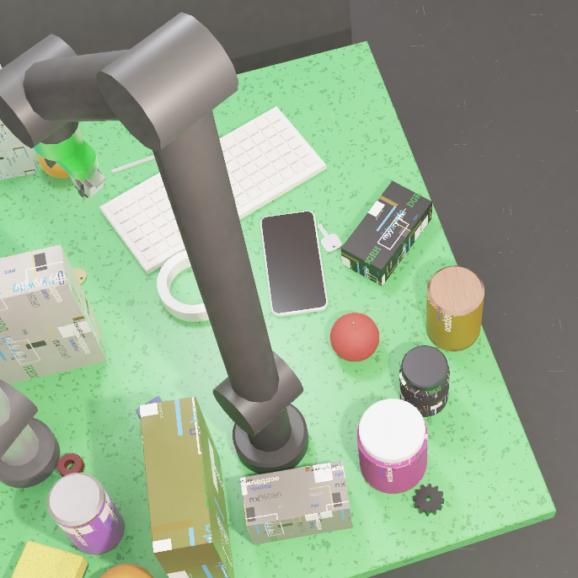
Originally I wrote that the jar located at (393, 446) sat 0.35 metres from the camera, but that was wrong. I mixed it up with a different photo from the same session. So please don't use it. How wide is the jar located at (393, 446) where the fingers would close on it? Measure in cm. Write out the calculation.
Depth: about 144.5 cm
Endpoints: (358, 446), (426, 446)
Size in pixels = 426 - 358 = 68 px
Focal length: about 1210 px
Real size = depth * size in pixels / focal length = 144.5 * 68 / 1210 = 8.1 cm
